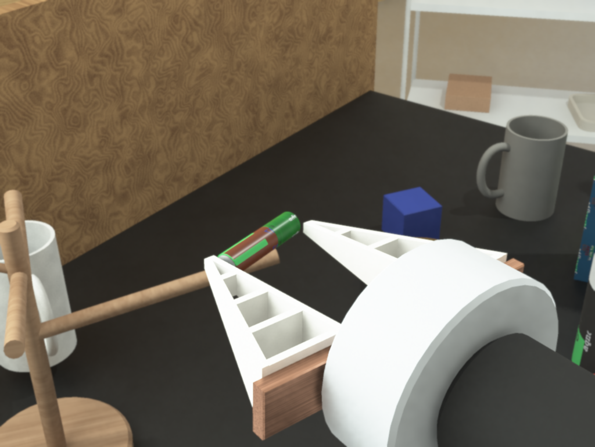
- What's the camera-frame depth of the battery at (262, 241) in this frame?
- 33 centimeters
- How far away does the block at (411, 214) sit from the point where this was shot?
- 92 centimeters
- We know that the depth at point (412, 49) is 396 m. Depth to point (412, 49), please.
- 396 m can't be right. It looks like about 396 centimeters.
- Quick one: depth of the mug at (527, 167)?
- 96 centimeters
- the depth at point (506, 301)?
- 25 centimeters
